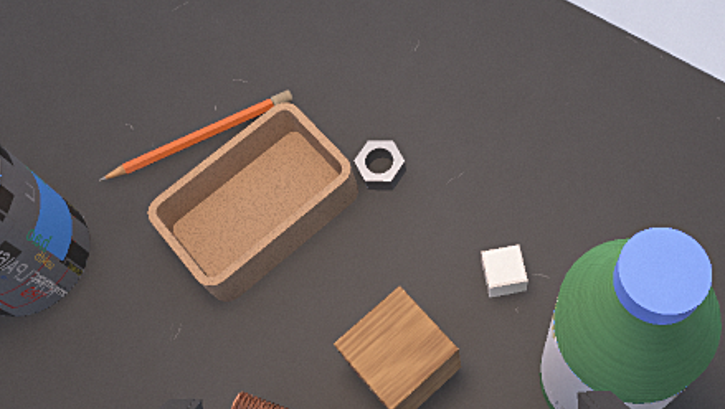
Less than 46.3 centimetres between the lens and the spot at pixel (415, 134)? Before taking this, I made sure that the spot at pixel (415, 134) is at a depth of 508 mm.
Nope
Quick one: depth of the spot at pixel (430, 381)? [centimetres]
The camera is 42 centimetres from the spot at pixel (430, 381).
